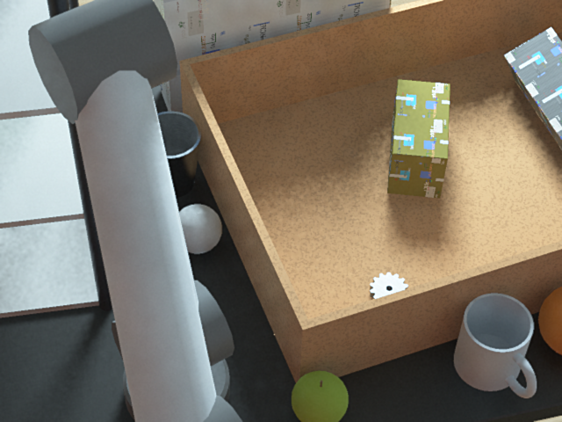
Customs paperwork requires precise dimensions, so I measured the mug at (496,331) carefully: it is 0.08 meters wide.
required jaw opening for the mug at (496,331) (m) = 0.08
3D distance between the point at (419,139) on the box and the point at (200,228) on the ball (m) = 0.29
